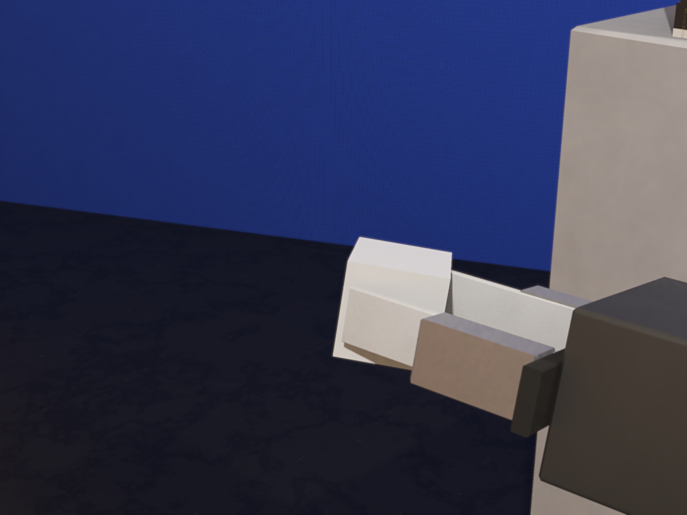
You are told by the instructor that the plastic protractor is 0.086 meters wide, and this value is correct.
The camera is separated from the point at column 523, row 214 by 2.989 meters.
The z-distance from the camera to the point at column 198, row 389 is 2.382 meters.
